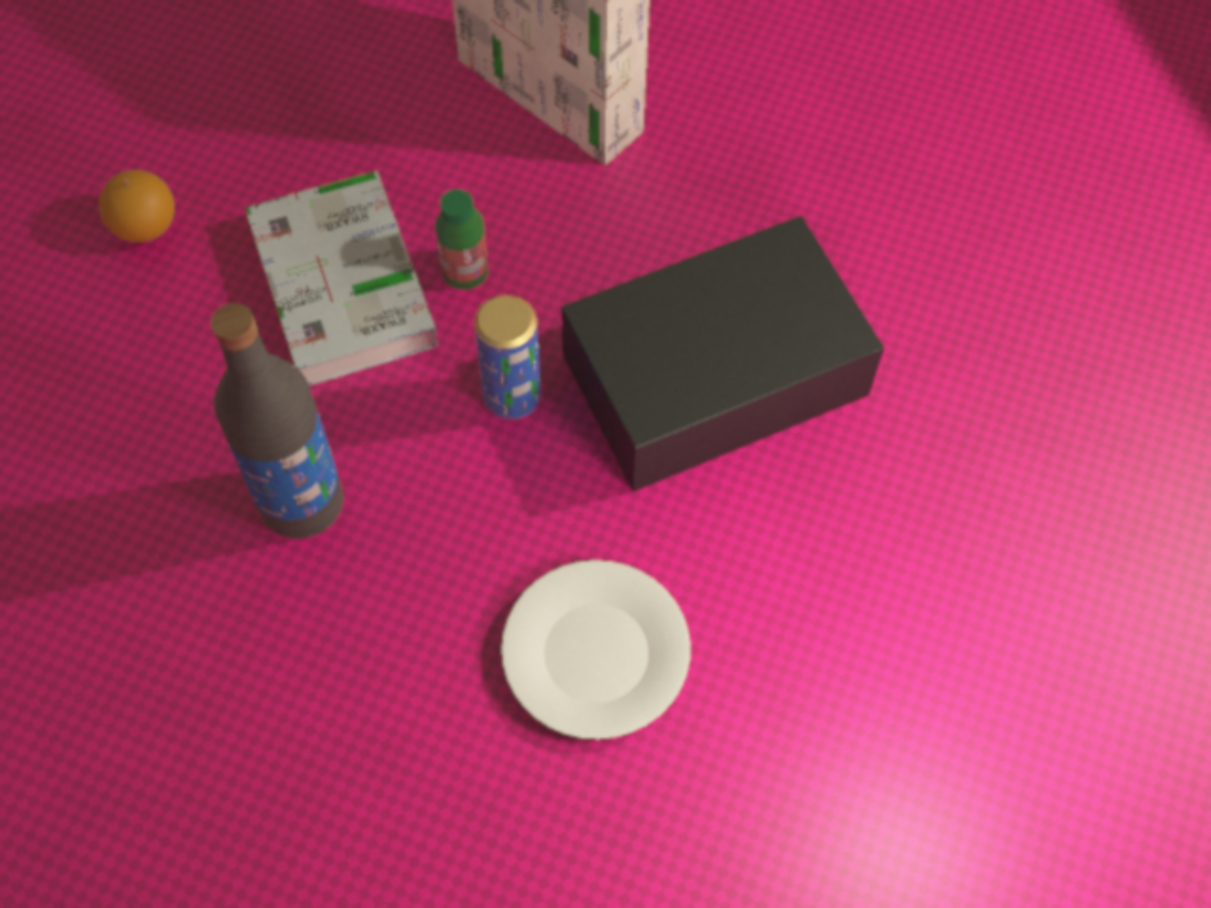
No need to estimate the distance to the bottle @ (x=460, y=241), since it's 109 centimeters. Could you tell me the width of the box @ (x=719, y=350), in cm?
13

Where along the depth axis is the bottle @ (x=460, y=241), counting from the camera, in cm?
109

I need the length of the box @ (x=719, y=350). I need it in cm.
20

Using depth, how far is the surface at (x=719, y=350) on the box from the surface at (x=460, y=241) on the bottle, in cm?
20

